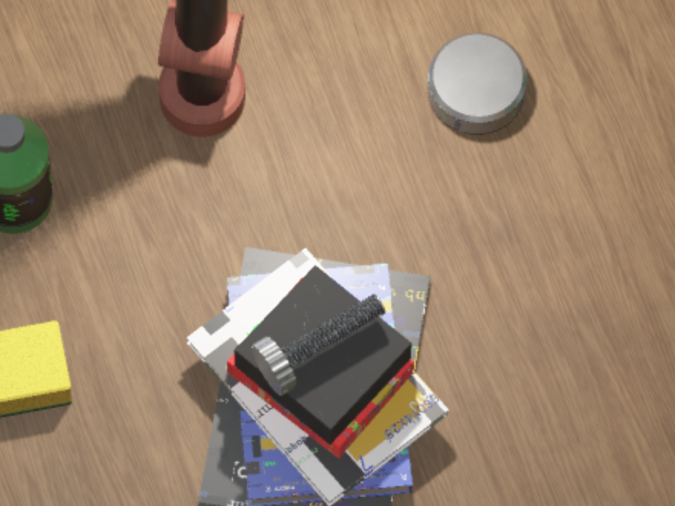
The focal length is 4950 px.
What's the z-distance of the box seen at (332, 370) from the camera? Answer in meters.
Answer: 4.08 m
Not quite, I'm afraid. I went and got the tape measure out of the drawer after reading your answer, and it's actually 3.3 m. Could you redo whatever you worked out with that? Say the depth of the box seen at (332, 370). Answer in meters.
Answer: 3.3 m
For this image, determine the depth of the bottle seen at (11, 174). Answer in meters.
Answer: 3.34 m
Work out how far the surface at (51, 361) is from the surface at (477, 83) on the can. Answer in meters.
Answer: 0.36 m
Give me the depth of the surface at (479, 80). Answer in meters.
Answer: 3.45 m
